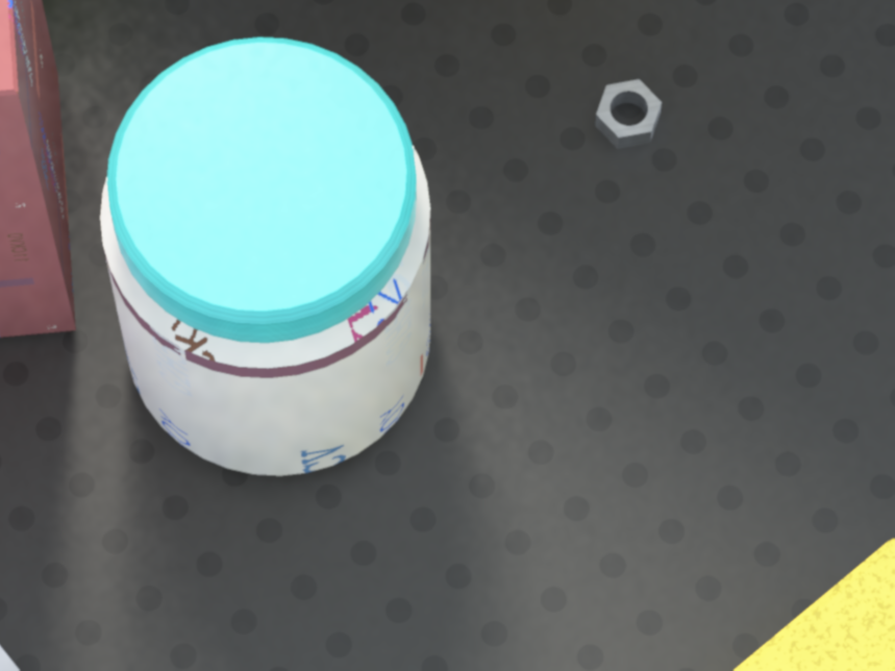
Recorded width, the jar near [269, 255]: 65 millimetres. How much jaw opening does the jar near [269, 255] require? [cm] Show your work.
Real size = 6.5 cm (given)
No estimate is needed, so the answer is 6.5 cm.
